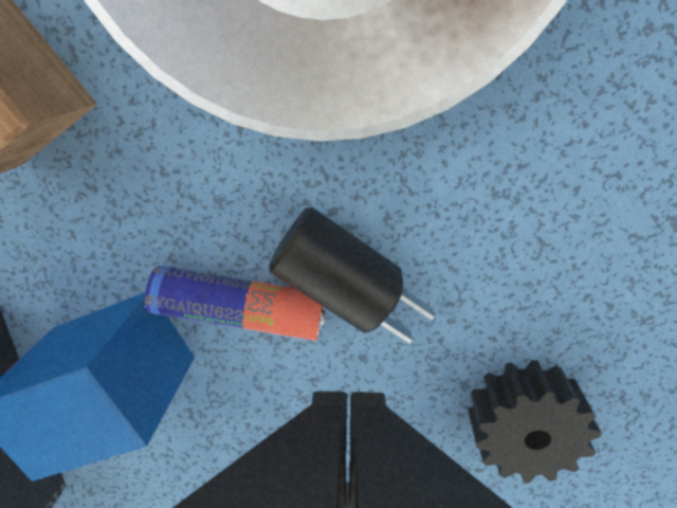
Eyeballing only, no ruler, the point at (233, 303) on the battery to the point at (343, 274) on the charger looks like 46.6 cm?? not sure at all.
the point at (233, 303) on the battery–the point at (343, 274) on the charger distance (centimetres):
4.6
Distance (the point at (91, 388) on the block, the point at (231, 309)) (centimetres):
5.1
